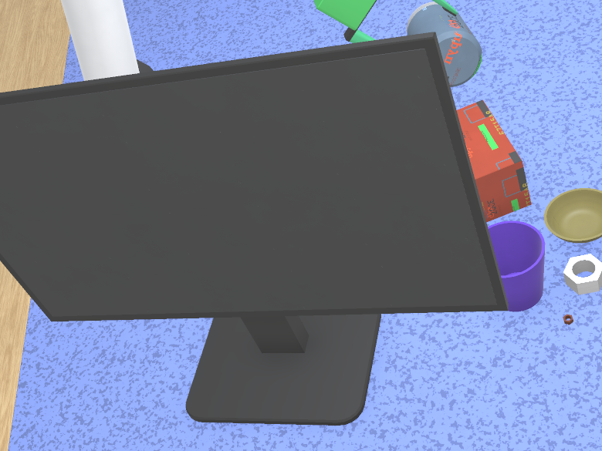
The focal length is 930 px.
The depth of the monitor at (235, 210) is 90 cm.
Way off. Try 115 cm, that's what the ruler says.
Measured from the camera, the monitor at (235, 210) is 115 cm away.
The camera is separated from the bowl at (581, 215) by 141 cm.
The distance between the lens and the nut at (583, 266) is 133 cm.
